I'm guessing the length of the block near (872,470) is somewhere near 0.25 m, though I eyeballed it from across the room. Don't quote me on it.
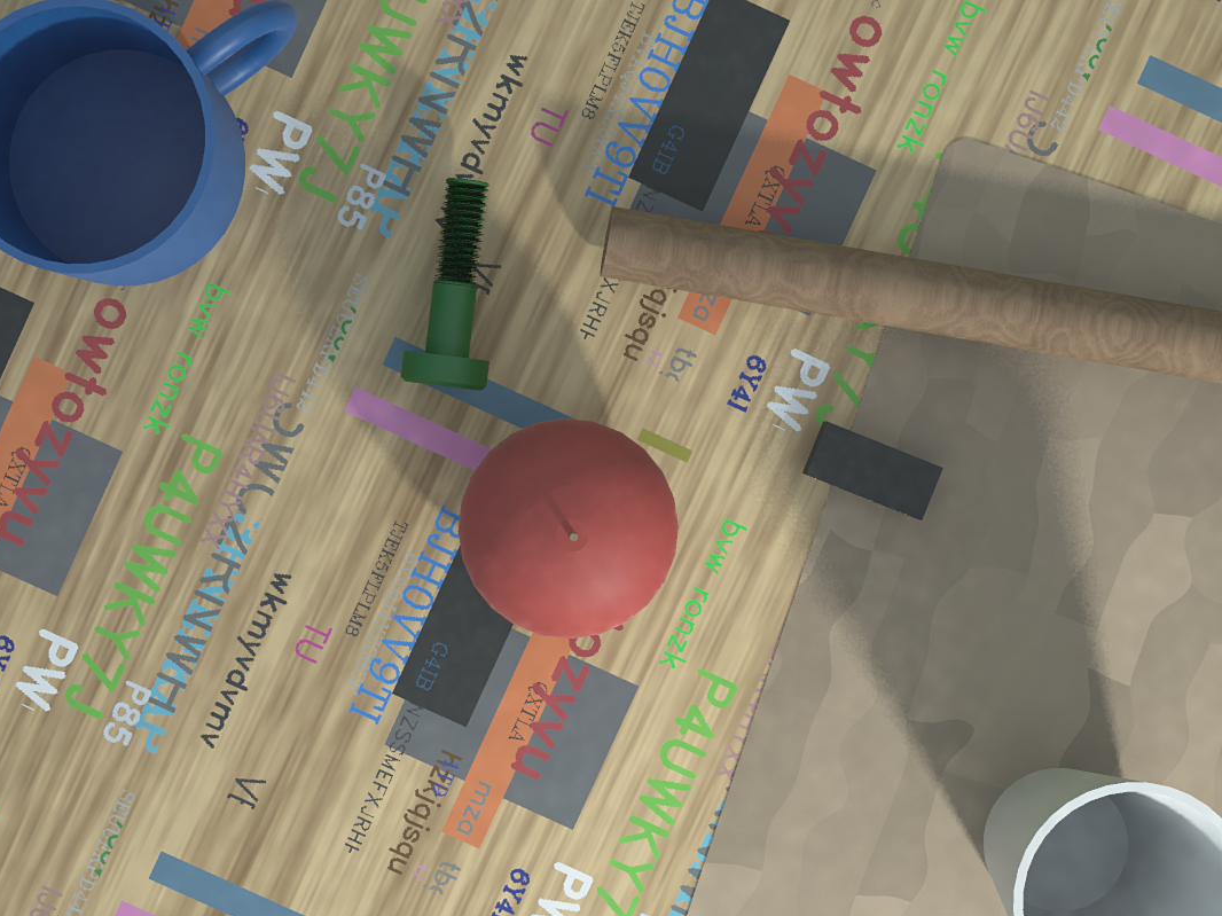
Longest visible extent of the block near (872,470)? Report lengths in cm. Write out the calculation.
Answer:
Distance: about 80.0 cm
Endpoints: (812, 446), (930, 493)
Span in the image = sqrt((930 - 812)^2 + (493 - 446)^2) = 127 px
Focal length: about 2260 px
Actual span = distance * span in the image / focal length = 80.0 * 127 / 2260 = 4.5 cm
